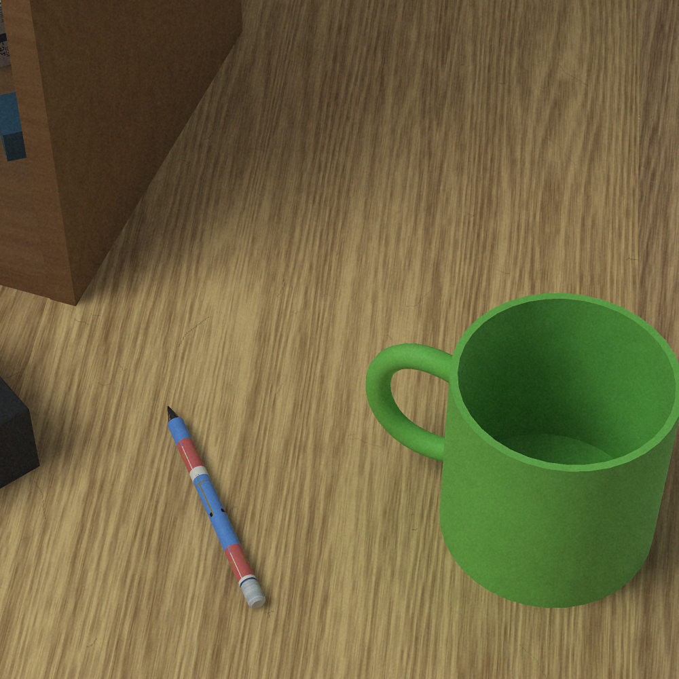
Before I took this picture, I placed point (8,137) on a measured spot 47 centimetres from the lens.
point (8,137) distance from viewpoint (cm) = 47
